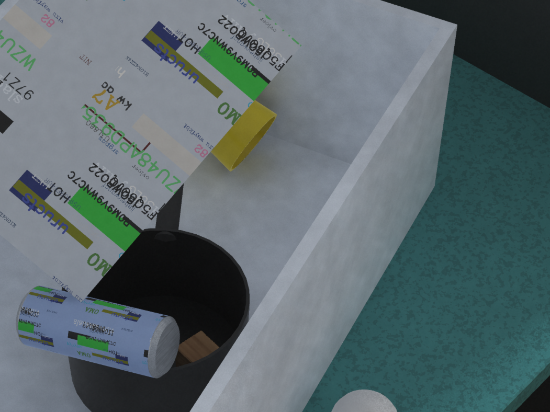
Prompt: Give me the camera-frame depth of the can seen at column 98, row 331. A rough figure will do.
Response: Around 126 centimetres.

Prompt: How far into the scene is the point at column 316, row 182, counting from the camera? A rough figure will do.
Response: Around 160 centimetres.

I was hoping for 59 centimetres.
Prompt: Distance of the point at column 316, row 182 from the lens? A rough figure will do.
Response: Around 160 centimetres.

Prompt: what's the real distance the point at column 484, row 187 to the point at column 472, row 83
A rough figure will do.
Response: Around 17 centimetres.

